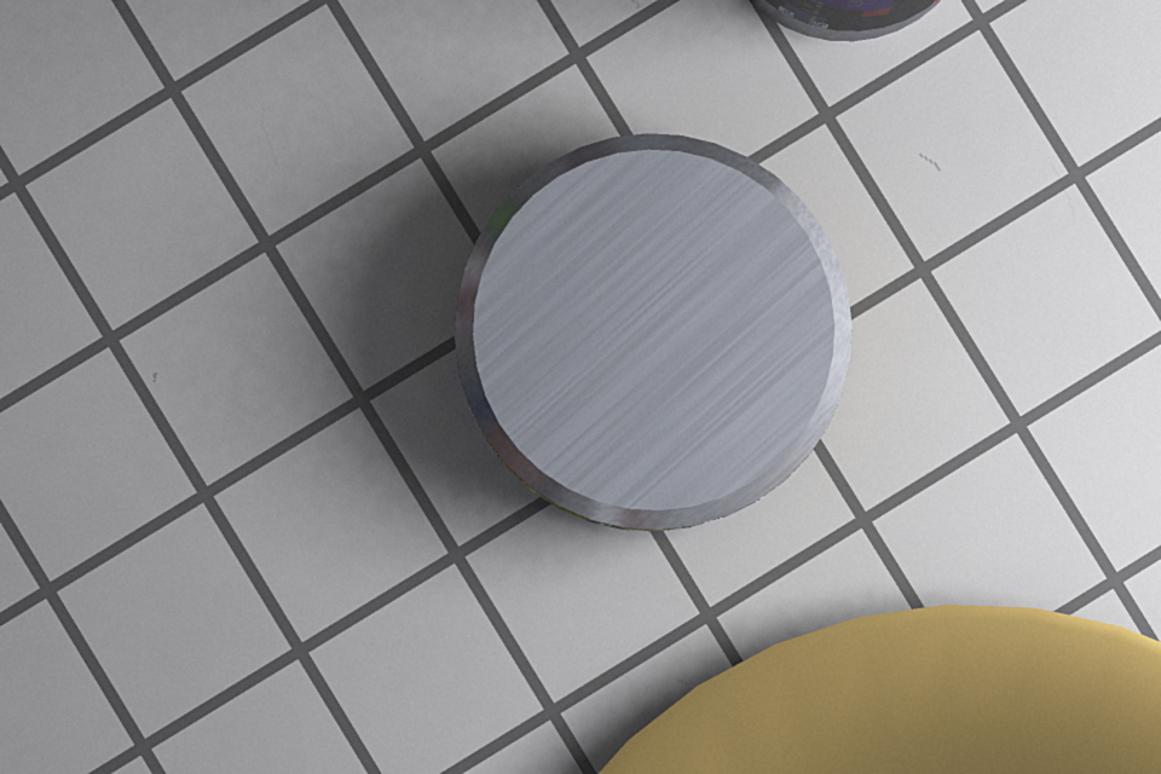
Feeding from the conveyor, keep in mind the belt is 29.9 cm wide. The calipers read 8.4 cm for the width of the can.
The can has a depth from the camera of 71.3 cm.
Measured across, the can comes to 8.4 cm.
